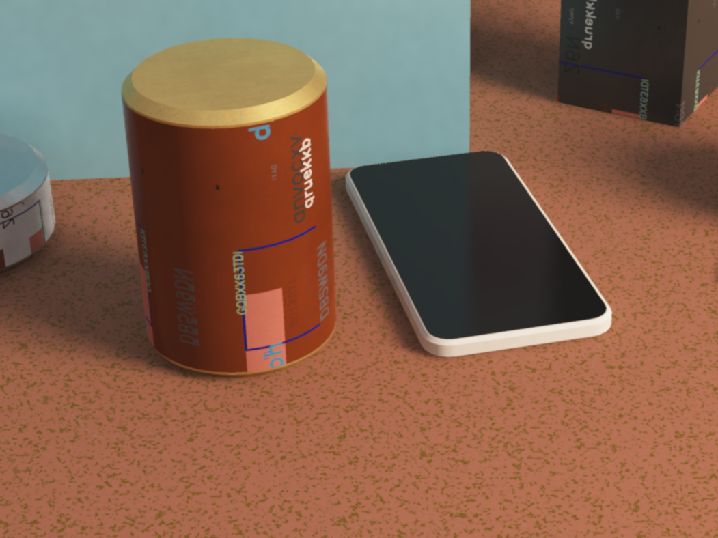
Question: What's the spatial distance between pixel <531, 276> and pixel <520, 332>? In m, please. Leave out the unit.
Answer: 0.041

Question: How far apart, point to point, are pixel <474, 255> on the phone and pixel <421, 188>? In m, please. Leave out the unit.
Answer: 0.065

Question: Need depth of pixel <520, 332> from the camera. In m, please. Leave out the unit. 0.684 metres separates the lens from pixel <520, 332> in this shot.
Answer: 0.684

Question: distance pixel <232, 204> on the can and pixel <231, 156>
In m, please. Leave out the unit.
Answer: 0.02

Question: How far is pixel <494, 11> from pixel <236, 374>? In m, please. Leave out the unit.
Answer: 0.419

